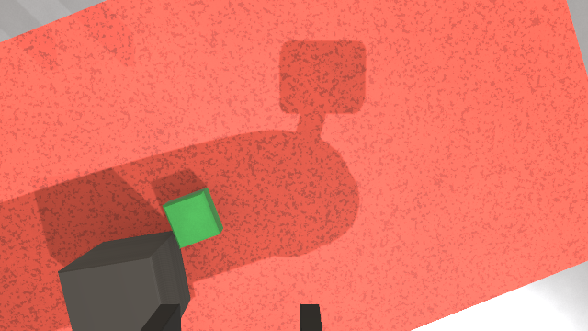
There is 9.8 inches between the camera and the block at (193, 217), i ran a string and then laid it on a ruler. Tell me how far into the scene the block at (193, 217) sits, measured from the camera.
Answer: 9.8 inches
